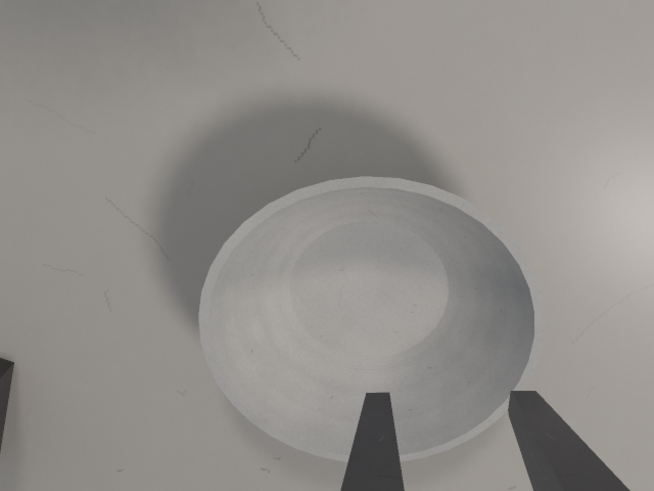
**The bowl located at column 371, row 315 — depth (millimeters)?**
202mm.

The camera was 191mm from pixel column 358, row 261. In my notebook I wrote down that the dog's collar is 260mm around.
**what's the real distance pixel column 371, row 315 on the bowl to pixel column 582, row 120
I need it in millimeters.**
91mm.

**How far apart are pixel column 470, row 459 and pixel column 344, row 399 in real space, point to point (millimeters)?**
67mm.

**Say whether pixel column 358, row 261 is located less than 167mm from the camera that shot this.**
Nope.

